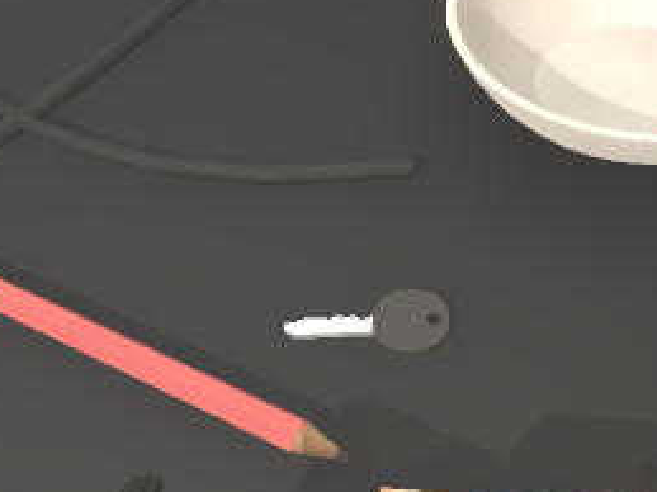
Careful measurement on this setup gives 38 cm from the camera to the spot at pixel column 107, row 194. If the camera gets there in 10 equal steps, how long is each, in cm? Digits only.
3.8
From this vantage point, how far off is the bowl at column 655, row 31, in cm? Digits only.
40.5
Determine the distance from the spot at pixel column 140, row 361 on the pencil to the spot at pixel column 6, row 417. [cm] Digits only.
5.2
